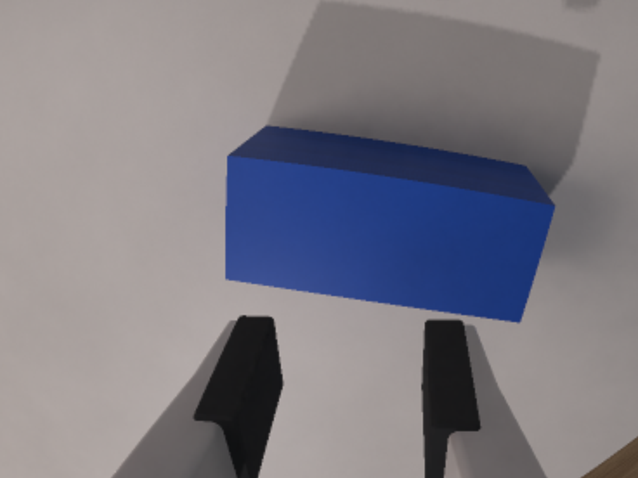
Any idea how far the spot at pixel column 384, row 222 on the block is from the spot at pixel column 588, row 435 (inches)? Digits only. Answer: 6.1
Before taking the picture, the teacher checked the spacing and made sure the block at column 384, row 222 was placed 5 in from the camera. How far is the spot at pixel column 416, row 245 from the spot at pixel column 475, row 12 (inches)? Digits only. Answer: 2.8
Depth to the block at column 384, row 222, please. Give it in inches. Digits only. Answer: 5
